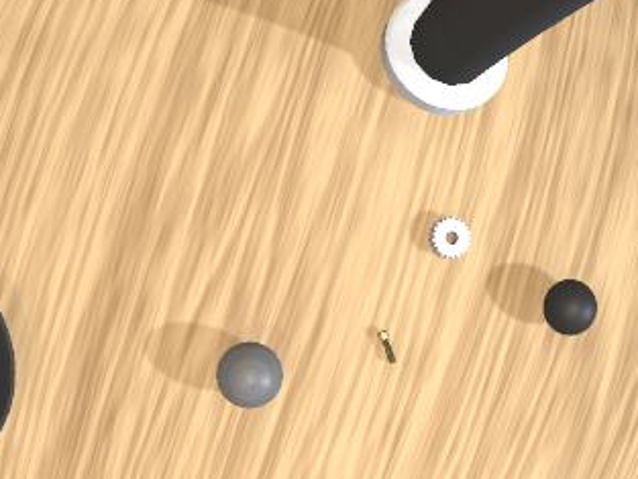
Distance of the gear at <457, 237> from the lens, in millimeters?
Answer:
424 millimeters.
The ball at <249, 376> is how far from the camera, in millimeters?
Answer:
371 millimeters.
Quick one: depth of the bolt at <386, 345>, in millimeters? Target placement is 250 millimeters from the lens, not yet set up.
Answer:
419 millimeters.
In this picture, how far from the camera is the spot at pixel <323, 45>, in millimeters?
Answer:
427 millimeters.
